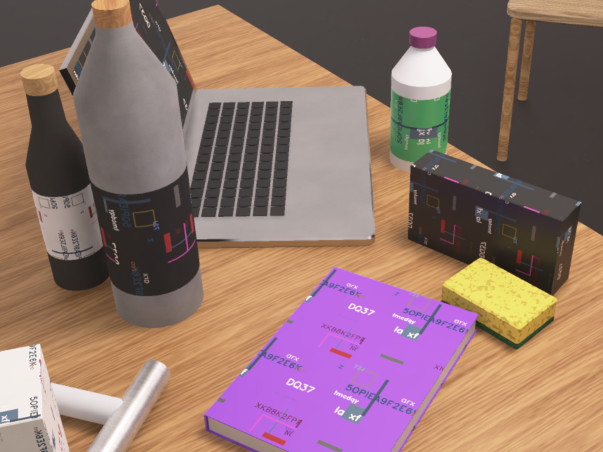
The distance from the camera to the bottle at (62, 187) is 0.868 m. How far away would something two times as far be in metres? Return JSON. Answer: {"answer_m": 1.736}
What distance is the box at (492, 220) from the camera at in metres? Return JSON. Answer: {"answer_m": 0.9}
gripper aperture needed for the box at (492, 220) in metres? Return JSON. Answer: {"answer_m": 0.092}
